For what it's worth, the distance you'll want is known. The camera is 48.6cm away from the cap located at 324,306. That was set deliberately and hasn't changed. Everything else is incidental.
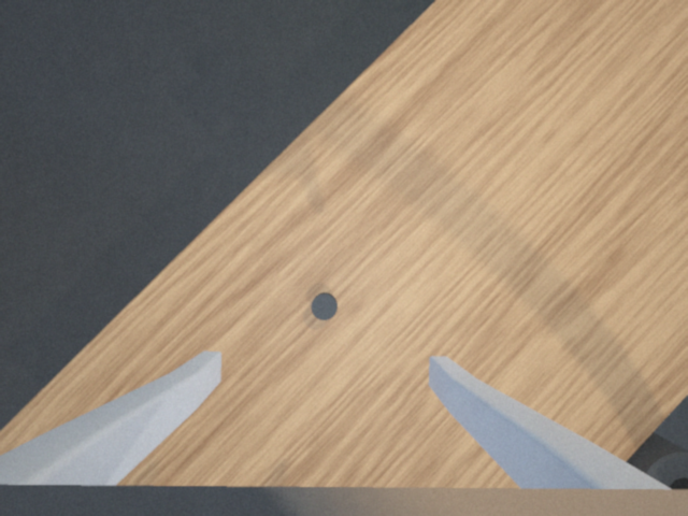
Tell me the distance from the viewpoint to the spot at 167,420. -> 14.3cm
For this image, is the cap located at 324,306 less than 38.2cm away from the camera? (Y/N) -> N
